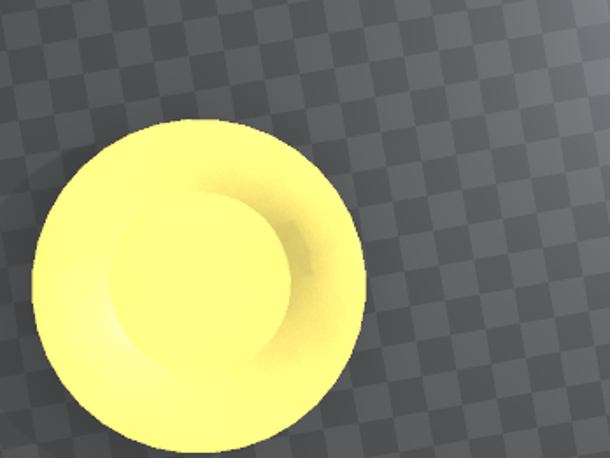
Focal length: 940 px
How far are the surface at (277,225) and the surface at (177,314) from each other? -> 5.9 cm
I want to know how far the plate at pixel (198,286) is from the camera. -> 41.1 cm
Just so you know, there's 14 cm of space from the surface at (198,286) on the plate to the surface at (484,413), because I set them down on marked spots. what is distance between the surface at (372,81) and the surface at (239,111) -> 6.1 cm
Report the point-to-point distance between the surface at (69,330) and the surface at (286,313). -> 9.5 cm
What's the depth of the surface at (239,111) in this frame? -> 41.3 cm
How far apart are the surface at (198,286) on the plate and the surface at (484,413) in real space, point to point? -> 14 cm
